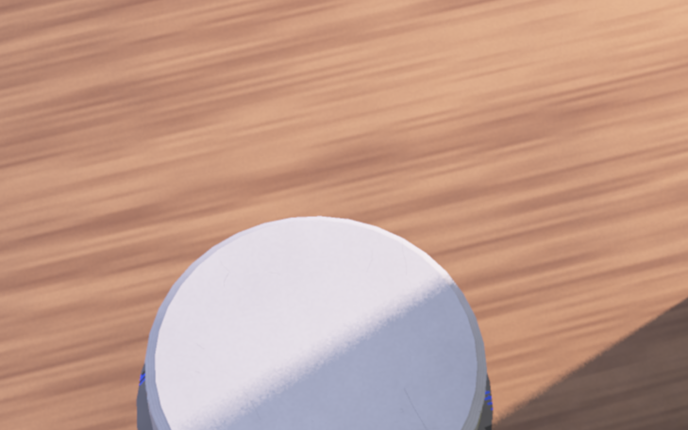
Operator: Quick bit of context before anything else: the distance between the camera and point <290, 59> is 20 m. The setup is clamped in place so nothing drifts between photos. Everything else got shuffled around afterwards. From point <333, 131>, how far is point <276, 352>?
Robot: About 5.7 inches.
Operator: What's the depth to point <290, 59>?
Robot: It looks closer to 20.4 inches, so I'd double-check that 20 m.
